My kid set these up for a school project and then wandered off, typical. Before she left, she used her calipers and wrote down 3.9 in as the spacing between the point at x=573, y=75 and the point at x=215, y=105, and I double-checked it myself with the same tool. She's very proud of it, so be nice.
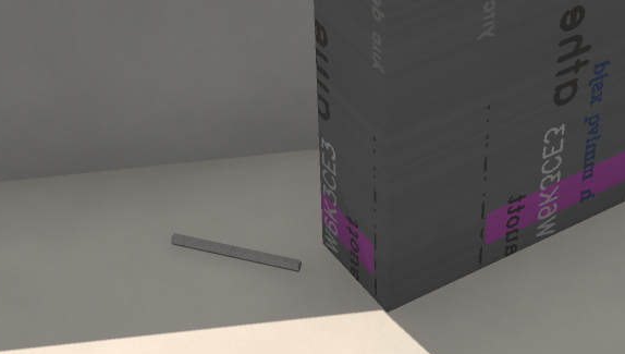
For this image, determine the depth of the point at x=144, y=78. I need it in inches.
About 16.3 in.
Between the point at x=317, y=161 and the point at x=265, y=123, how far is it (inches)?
About 0.7 in.
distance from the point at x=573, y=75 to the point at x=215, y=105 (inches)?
3.9 in.
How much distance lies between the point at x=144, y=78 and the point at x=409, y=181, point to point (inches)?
About 3.4 in.
